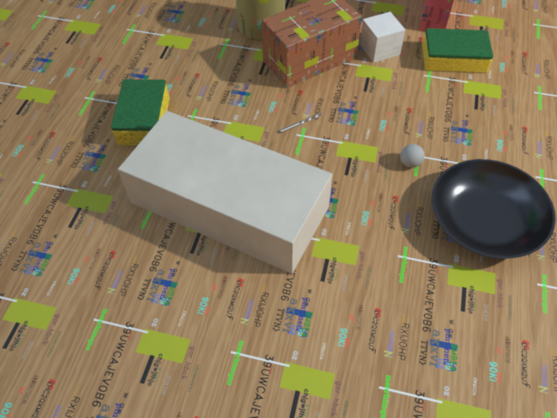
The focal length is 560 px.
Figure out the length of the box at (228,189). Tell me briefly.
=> close to 9 inches
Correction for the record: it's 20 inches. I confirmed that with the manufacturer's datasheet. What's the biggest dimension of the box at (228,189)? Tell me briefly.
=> 20 inches, as you mentioned.
